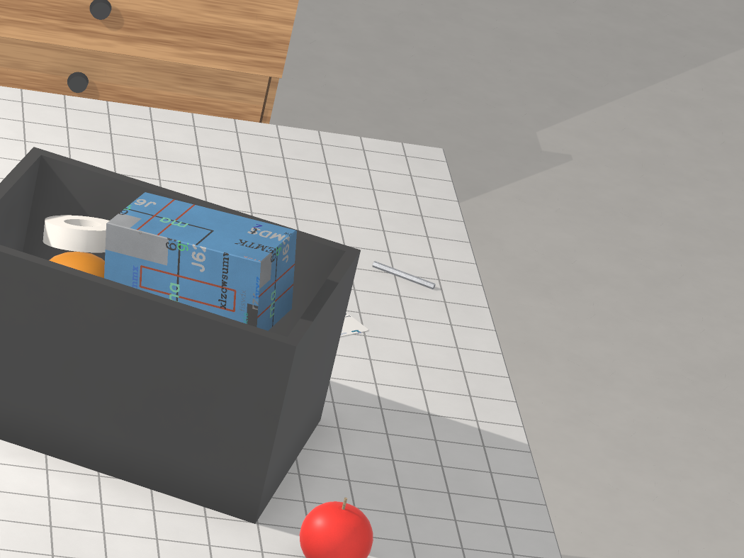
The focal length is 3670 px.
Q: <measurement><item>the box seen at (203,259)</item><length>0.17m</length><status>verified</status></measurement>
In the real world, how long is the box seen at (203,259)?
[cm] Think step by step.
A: True size ≈ 17.0 cm (from the question)
So the length is 17.0 cm.
